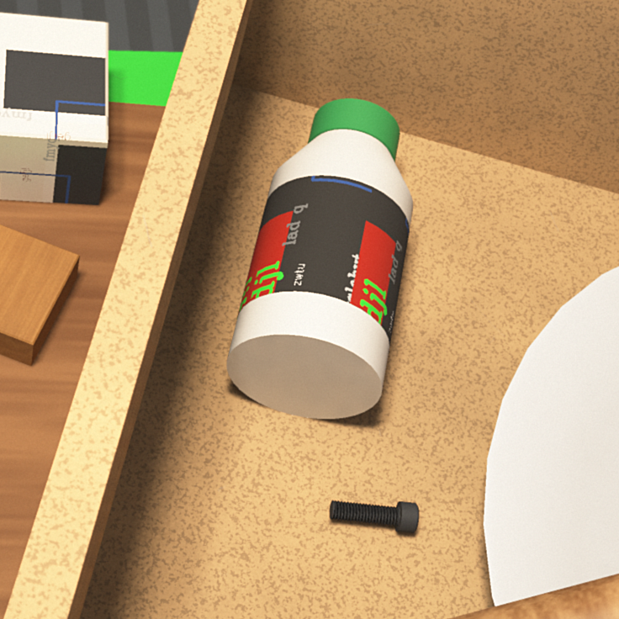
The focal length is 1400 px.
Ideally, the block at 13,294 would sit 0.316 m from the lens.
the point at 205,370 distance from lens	0.44 m
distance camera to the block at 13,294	0.427 m
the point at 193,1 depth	1.706 m
